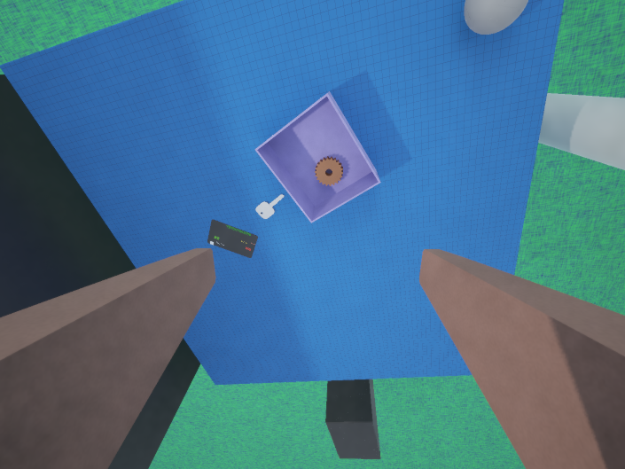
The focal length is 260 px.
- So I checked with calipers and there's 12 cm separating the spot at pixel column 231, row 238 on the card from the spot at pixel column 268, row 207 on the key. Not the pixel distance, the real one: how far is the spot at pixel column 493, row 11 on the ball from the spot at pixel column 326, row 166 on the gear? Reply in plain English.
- Straight line: 28 cm.
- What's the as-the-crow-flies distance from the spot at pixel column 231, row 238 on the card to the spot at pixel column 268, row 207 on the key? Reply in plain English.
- From what you told me, 12 cm.
